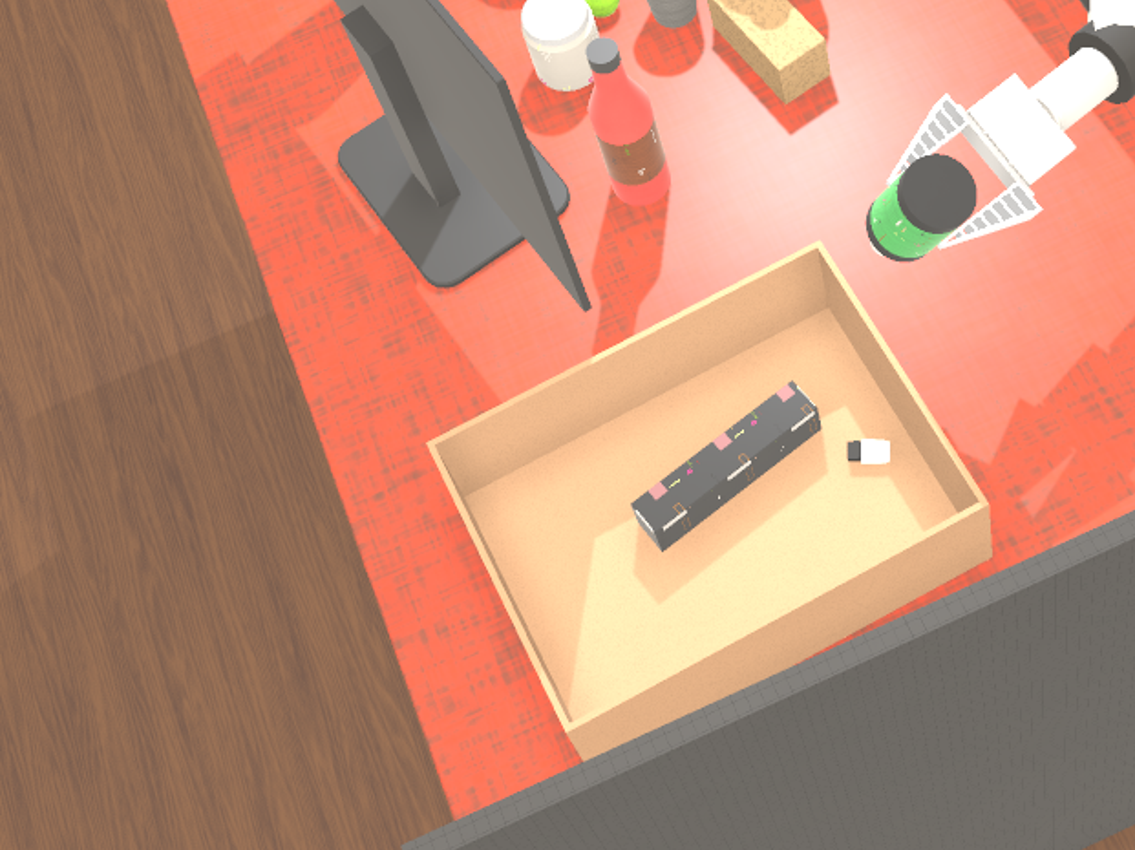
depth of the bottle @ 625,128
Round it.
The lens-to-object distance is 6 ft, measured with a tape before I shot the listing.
6 ft

